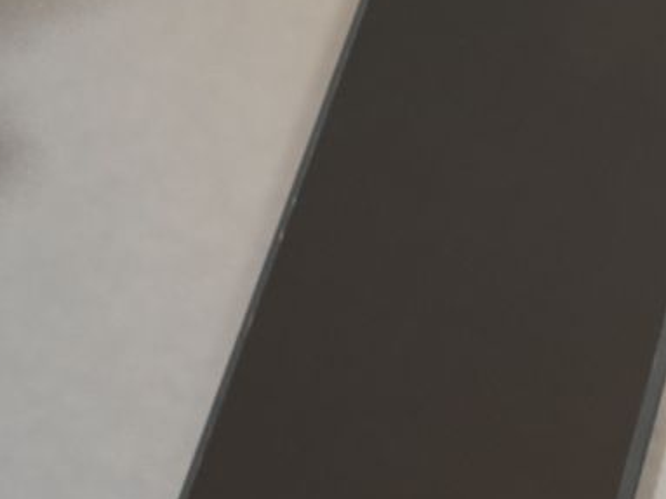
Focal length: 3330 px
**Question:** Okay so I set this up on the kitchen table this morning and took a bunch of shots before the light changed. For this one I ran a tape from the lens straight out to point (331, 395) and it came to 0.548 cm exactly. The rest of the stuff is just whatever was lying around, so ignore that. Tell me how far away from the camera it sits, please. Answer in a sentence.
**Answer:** About 0.548 m, going by the photo. Is 0.548 cm a typo?

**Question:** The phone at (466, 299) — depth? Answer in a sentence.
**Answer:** It's 0.559 m away.

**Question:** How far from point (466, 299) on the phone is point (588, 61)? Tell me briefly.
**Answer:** Straight line: 0.057 m.

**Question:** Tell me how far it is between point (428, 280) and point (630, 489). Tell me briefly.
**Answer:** About 0.053 m.

